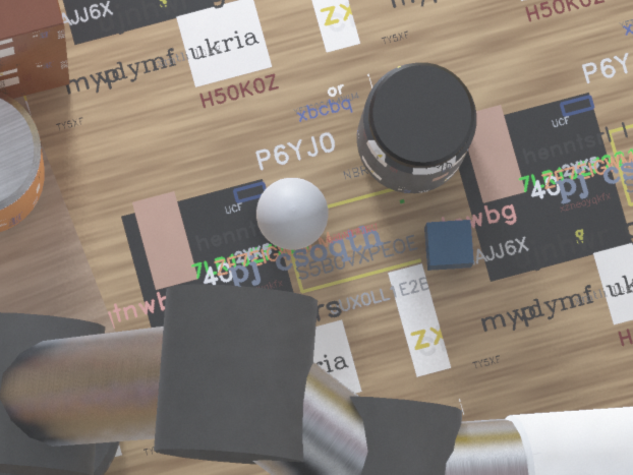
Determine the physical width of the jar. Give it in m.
about 0.06 m
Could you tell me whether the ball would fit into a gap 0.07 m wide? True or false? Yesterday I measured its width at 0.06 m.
true
